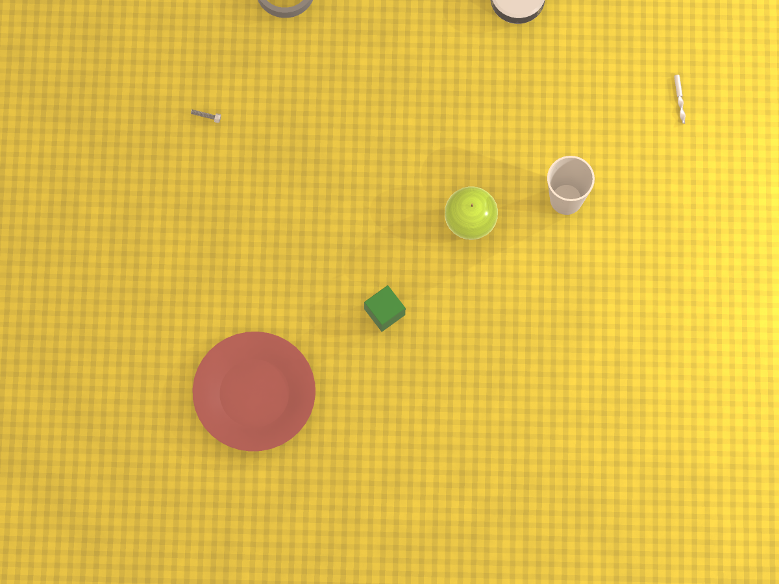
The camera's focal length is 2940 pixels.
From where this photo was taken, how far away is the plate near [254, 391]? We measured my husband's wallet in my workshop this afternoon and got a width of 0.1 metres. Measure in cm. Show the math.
Actual size ≈ 18.2 cm
Edges: (193, 391), (315, 391)
Size in the image = 315 − 193 = 122 px
Distance from the camera = focal length × actual size ÷ size in the image = 2940 × 18.2 ÷ 122 = 438.6 cm
